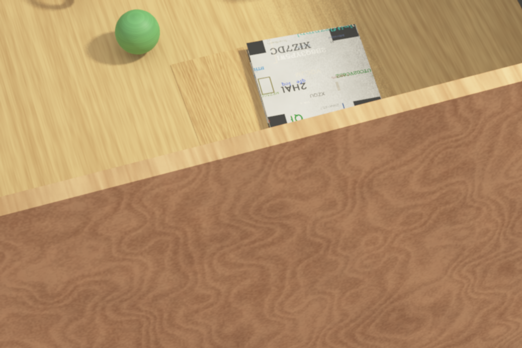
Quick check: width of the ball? ~0.06 m
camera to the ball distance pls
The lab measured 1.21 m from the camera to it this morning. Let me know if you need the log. 1.21 m
